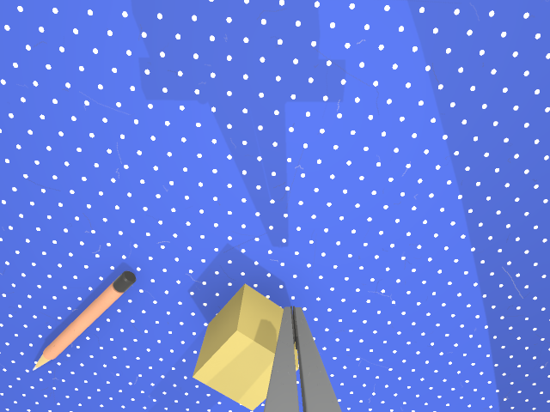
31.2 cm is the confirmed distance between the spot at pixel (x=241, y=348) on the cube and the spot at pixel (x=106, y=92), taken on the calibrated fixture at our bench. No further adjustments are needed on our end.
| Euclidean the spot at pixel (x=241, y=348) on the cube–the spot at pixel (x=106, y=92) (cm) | 31.2 |
